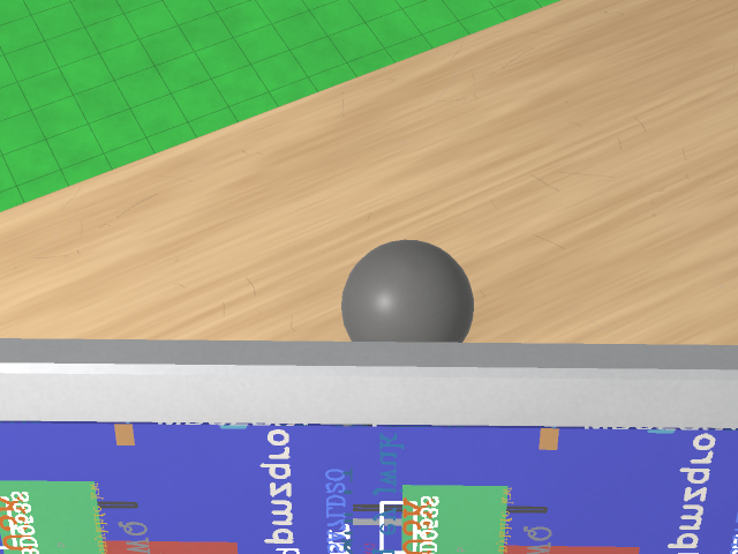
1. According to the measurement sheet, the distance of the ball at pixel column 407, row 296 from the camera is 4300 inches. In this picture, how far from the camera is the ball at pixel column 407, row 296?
I think there's been a mix-up: it looks like 14.2 inches, not 4300 inches.
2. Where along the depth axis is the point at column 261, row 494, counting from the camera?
7.1 inches
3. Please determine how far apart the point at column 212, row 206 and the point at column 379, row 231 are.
2.3 inches
